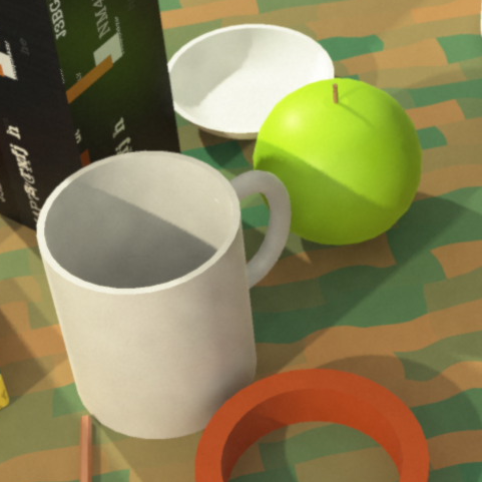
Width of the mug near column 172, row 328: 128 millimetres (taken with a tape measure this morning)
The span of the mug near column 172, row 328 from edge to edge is 128 millimetres.
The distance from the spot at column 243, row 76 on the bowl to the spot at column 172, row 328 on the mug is 356 millimetres.
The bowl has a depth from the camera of 1072 millimetres.
